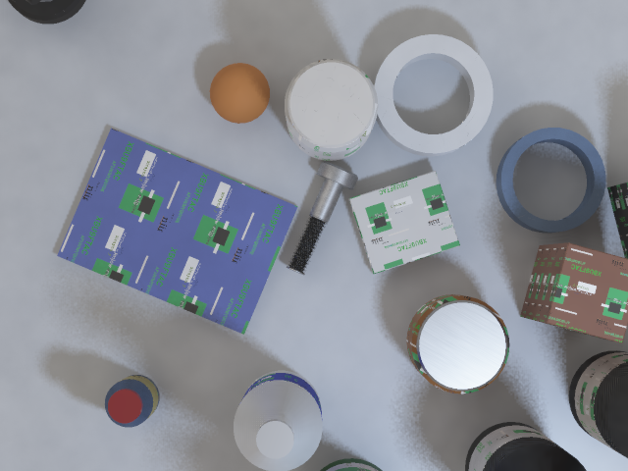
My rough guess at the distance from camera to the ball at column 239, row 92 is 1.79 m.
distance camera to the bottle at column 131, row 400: 1.65 m
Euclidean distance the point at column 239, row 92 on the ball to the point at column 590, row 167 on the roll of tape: 0.33 m
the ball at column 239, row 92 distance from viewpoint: 1.71 m
